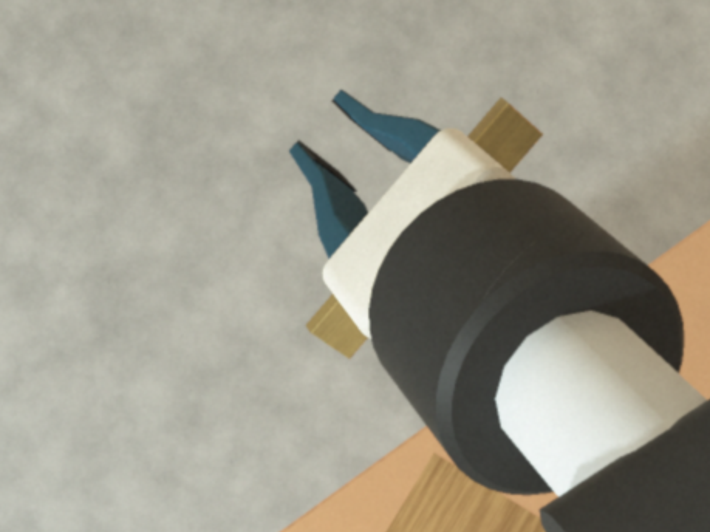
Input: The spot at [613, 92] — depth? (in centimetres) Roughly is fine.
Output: The spot at [613, 92] has a depth from the camera of 176 centimeters.
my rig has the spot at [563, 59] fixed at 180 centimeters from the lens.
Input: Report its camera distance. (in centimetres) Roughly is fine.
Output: The spot at [563, 59] sits 180 centimeters from the camera.
